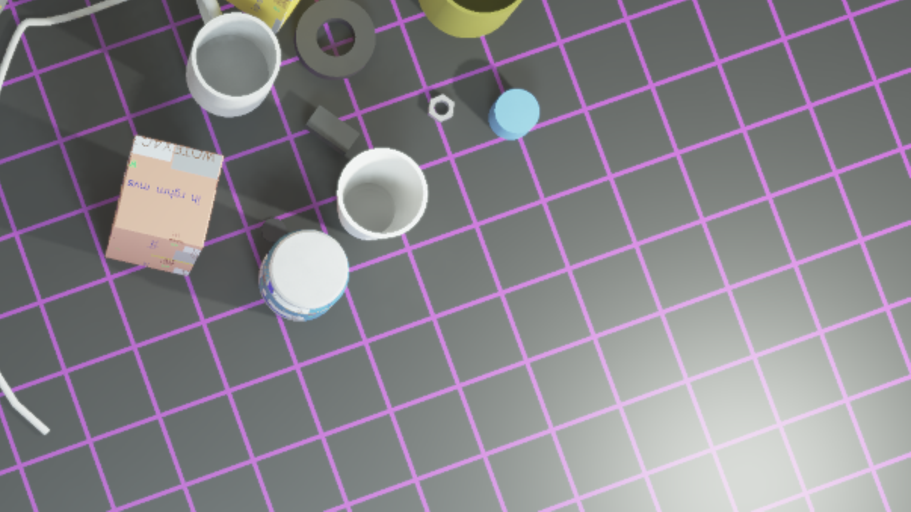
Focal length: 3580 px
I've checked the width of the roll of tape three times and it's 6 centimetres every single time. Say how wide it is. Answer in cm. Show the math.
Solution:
True span ≈ 6.0 cm (your figure)
Answer: 6.0 cm
